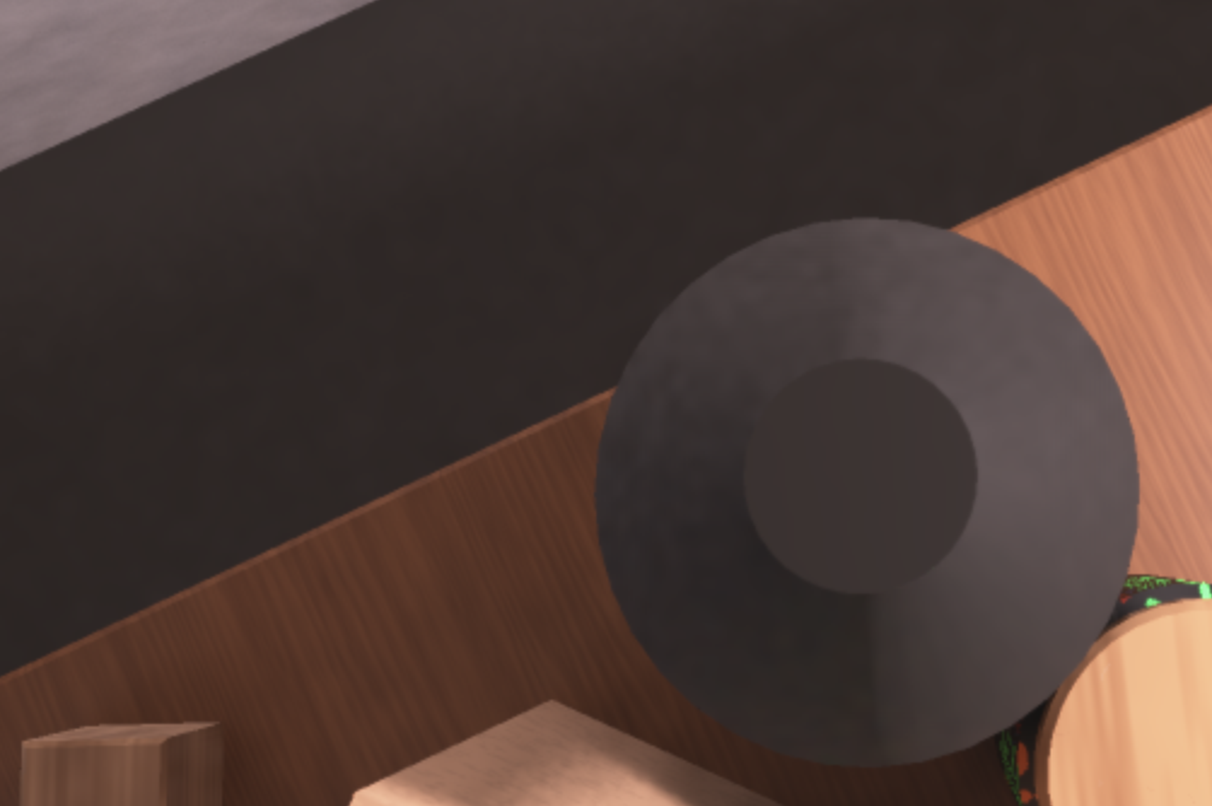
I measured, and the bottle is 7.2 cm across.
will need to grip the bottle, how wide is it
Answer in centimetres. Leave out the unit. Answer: 7.2
